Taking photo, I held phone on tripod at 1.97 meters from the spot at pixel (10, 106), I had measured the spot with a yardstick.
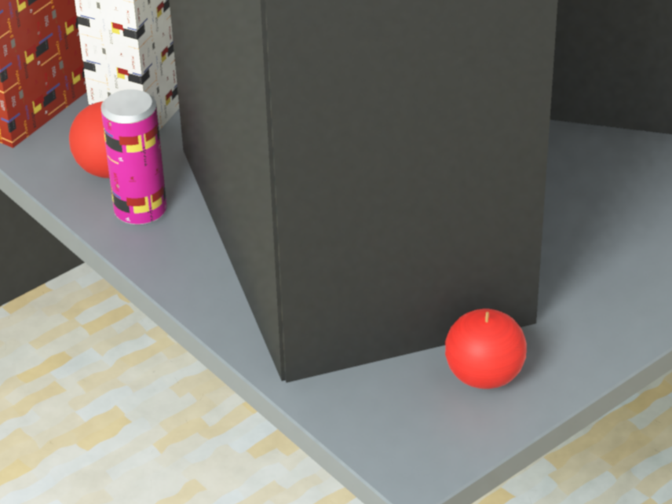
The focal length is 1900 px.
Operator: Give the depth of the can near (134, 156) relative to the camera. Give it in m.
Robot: roughly 1.84 meters
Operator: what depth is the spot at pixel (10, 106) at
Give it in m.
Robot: 1.97 meters
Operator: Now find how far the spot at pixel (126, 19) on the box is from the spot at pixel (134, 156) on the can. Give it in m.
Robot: roughly 0.16 meters
